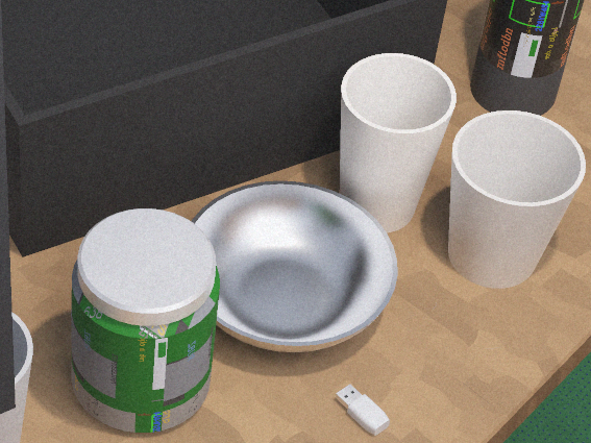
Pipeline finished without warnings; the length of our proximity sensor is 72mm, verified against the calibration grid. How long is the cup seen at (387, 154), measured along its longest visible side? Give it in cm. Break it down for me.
Distance ~ 117.6 cm
Endpoints: (356, 202), (412, 56)
Size in pixels = sqrt((412 - 356)**2 + (202 - 56)**2) = 156 px
Focal length ~ 1850 px
Real size = distance * size in pixels / focal length = 117.6 * 156 / 1850 = 9.9 cm
